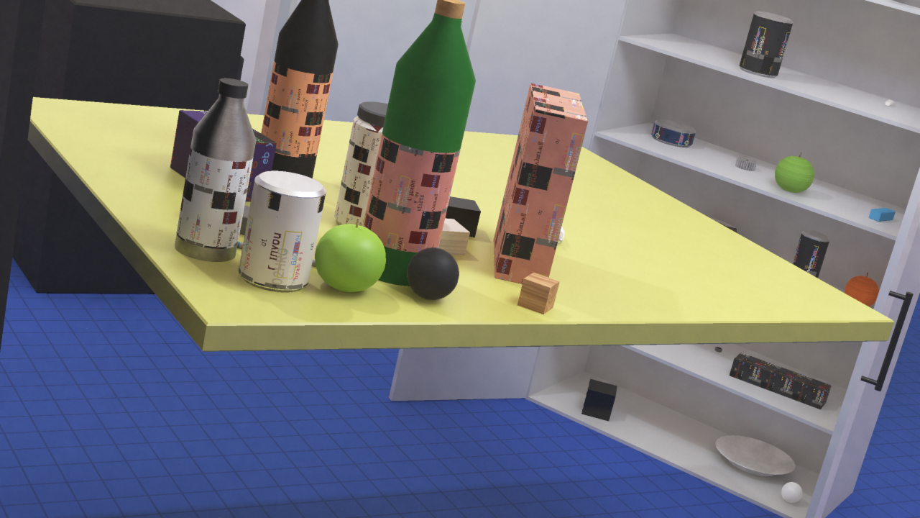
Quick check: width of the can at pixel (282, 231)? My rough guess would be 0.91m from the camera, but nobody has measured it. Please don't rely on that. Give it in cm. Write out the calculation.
Depth ≈ 148.7 cm
Edges: (246, 225), (316, 238)
Span in pixels = sqrt((316 - 246)^2 + (238 - 225)^2) = 71 px
Focal length ≈ 1450 px
Physical span = depth * span in pixels / focal length = 148.7 * 71 / 1450 = 7.3 cm
